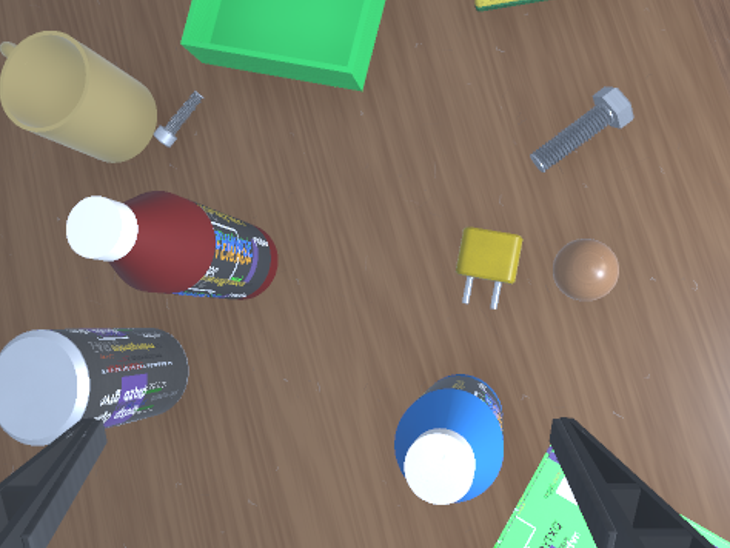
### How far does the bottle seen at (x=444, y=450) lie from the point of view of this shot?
Estimated at 10.5 inches.

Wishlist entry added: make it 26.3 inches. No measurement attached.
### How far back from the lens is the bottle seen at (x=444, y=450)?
Close to 10.5 inches.

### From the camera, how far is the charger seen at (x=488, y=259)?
It's about 16.1 inches away.

